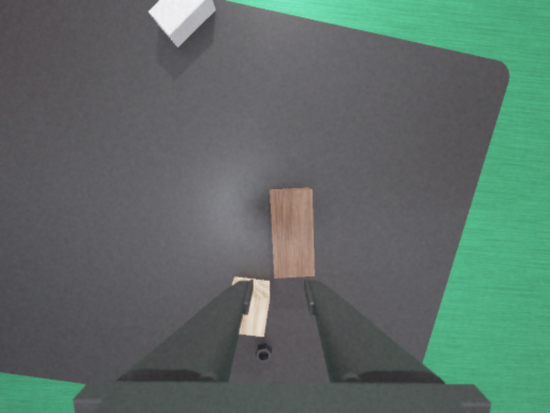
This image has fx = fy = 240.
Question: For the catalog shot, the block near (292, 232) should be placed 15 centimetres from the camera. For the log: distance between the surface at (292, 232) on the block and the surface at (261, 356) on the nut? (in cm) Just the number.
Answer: 15

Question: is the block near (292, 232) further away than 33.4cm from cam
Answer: no

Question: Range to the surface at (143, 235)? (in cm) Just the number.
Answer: 24

